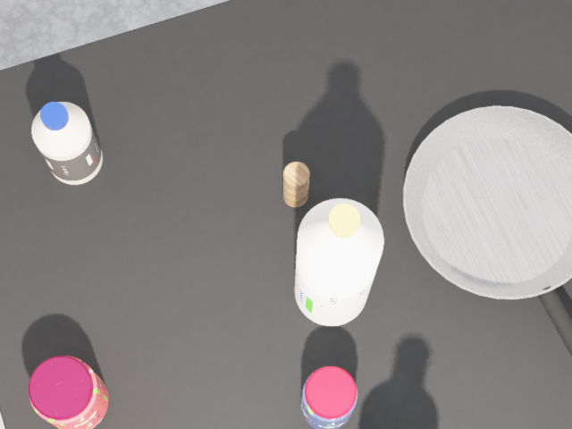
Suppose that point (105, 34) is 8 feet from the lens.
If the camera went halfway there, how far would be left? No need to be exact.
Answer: 4 feet
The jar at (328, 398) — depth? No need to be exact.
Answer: about 4 feet
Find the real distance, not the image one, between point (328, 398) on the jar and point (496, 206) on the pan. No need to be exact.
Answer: about 1 foot
